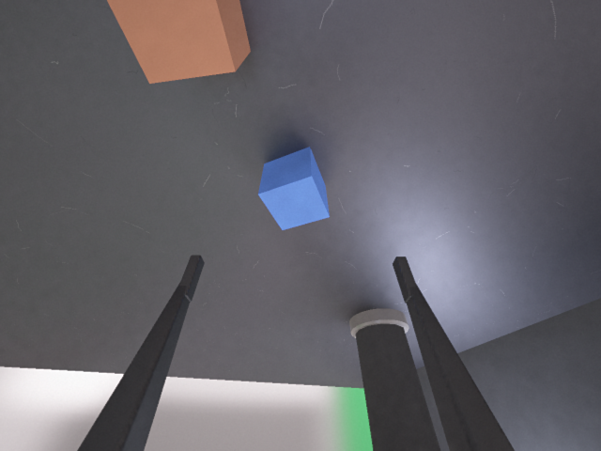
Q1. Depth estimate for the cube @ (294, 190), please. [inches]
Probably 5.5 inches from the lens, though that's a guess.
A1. 5.8 inches.

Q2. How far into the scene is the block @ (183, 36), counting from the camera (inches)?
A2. 3.4 inches.

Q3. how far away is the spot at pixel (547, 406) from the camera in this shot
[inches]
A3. 15.3 inches.

